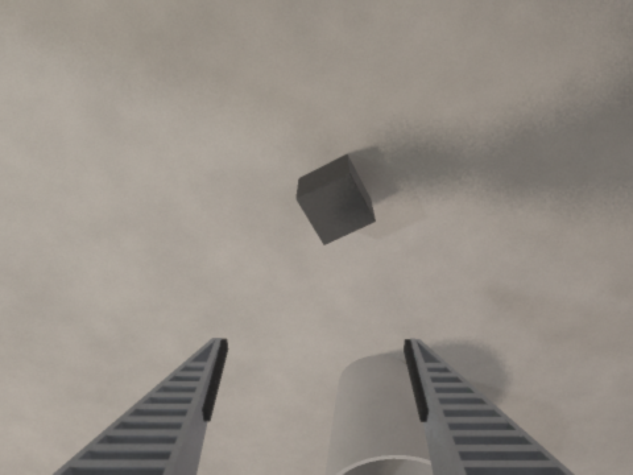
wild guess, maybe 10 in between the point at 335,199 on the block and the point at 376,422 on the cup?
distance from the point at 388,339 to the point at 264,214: 5 in
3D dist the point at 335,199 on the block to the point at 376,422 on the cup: 5 in
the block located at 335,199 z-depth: 10 in
